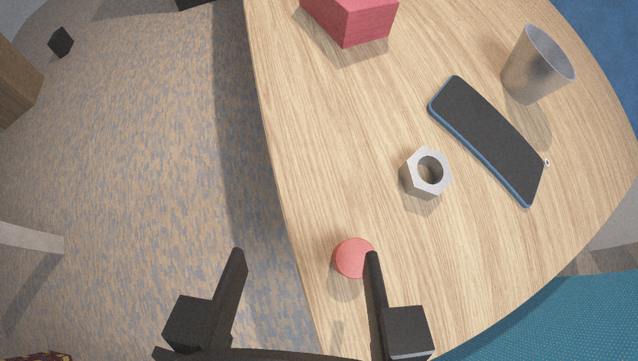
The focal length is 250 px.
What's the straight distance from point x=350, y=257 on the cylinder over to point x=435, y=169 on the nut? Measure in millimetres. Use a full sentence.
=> As the crow flies, point x=350, y=257 on the cylinder to point x=435, y=169 on the nut is 110mm.
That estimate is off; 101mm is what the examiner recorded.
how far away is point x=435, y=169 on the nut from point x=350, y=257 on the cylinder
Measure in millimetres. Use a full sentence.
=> Going straight from point x=350, y=257 on the cylinder to point x=435, y=169 on the nut covers 101mm.
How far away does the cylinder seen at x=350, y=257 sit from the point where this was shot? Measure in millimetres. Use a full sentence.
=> The camera sees the cylinder seen at x=350, y=257 at a depth of 149mm.
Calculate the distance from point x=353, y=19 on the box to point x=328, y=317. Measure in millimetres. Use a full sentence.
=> The distance from point x=353, y=19 on the box to point x=328, y=317 is 247mm.
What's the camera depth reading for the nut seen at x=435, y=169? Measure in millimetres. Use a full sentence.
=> The camera sees the nut seen at x=435, y=169 at a depth of 188mm.
